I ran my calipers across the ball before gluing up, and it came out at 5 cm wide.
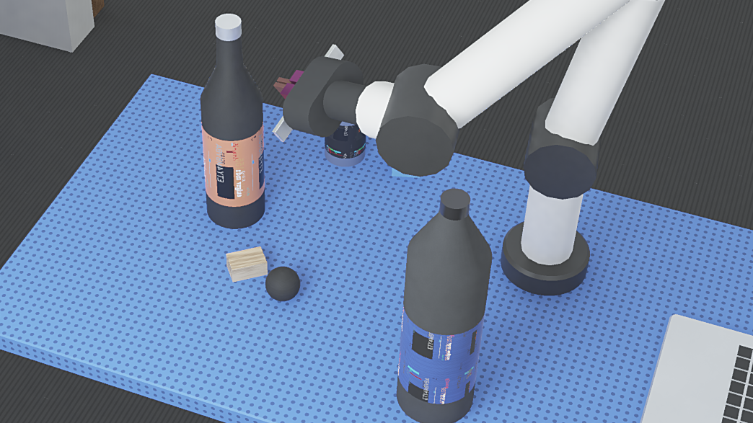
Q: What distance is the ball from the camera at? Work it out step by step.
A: Physical size ≈ 5.0 cm (given)
Opposite edges: (265, 283), (299, 283)
Apparent size = 299 − 265 = 34 px
Focal length ≈ 1410 px
Distance = focal length × physical size / apparent size = 1410 × 5.0 / 34 = 207.4 cm
